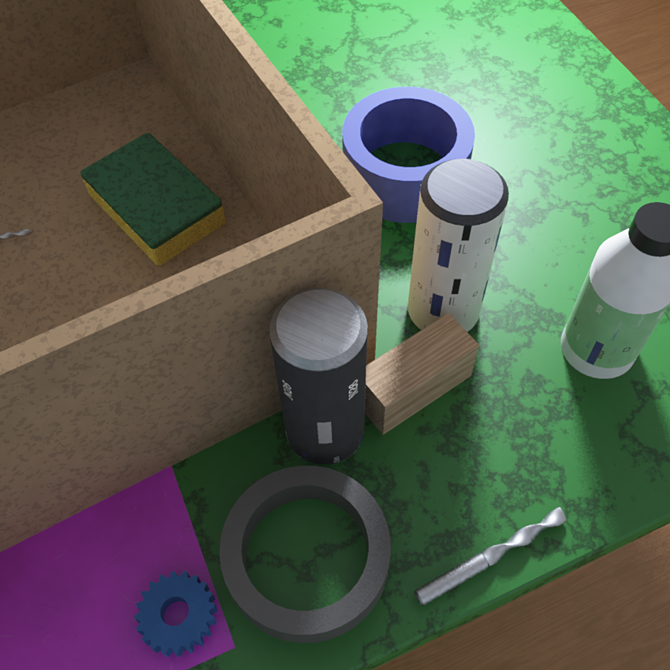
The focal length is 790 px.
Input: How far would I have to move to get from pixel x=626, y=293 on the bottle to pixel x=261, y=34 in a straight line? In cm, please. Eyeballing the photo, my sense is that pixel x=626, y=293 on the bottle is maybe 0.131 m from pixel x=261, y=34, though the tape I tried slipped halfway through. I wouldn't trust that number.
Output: 45.9 cm
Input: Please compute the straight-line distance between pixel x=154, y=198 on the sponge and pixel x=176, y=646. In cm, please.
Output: 33 cm
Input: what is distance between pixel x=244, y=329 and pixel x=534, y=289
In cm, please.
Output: 25.4 cm
